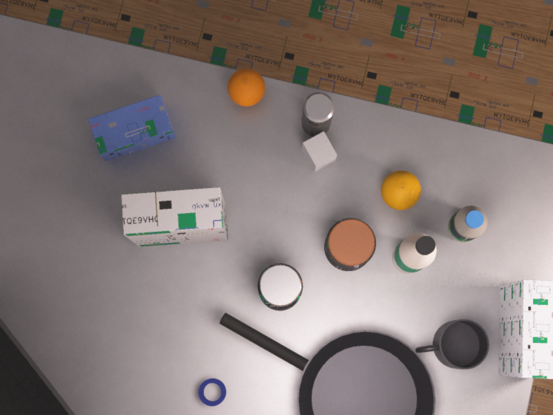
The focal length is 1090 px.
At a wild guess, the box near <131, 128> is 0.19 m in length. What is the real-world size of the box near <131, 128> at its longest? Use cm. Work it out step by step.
Distance ≈ 191.8 cm
Edge pixels: (95, 140), (168, 116)
Span in pixels = √((168 - 95)² + (140 - 116)²) = 77 px
True span = distance × span in pixels / focal length = 191.8 × 77 / 1090 = 13.5 cm
